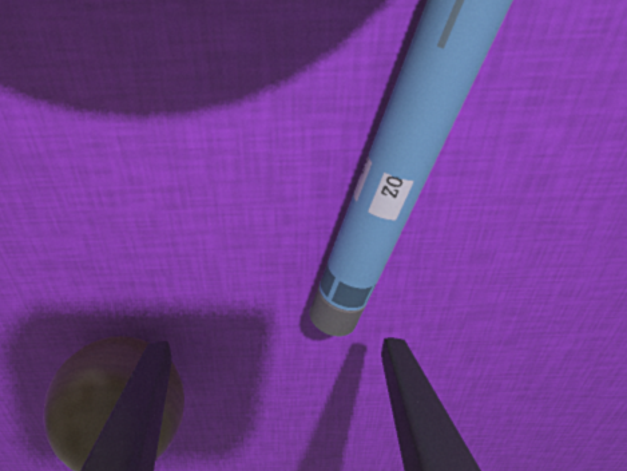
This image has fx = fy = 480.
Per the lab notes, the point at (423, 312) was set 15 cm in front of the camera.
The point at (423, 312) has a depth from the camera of 15 cm.
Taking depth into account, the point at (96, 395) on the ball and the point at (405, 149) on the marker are 9.6 cm apart.
